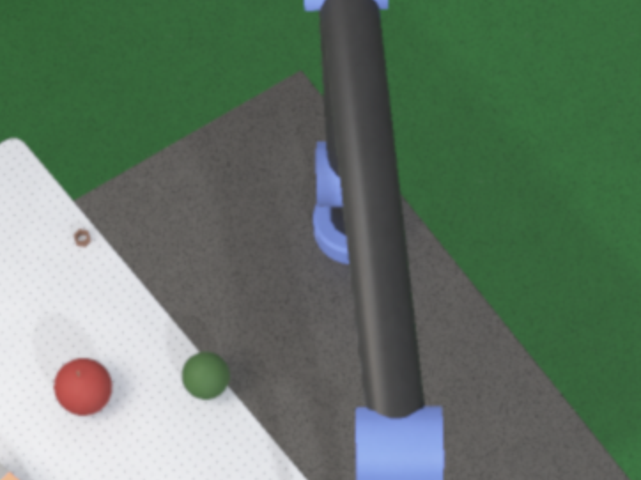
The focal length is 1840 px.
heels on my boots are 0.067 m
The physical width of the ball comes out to 0.05 m.
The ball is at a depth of 2.11 m.
